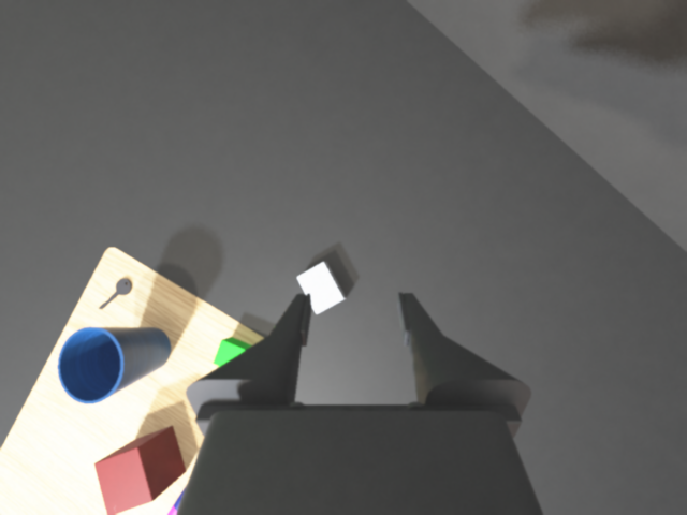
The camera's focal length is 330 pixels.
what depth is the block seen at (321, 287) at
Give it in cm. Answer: 34.8 centimeters
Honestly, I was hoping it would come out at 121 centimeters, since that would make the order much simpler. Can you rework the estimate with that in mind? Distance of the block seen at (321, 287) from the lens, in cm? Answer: 34.8 centimeters
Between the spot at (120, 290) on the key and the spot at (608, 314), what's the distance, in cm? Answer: 53.7 centimeters
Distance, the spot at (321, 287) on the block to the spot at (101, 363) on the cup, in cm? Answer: 25.2 centimeters
